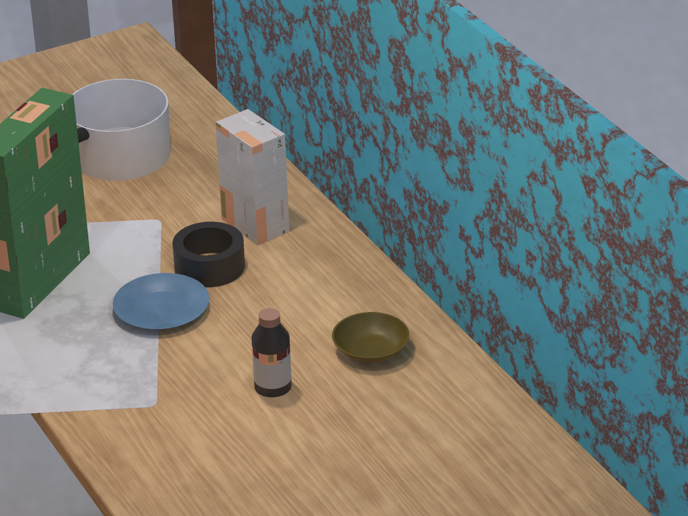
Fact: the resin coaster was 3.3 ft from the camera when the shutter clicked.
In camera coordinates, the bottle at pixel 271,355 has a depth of 10.6 ft.
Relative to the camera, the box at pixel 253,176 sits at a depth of 11.6 ft.
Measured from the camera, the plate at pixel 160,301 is 11.4 ft away.
